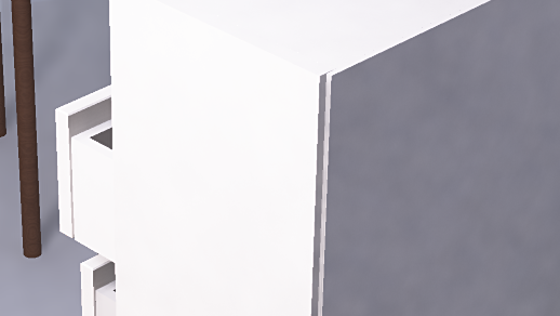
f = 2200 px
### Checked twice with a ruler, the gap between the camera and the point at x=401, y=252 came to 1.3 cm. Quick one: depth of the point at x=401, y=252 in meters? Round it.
That 1.3 cm doesn't fit this picture. I'd estimate 1.3 m.

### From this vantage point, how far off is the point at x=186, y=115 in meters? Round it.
About 1.3 m

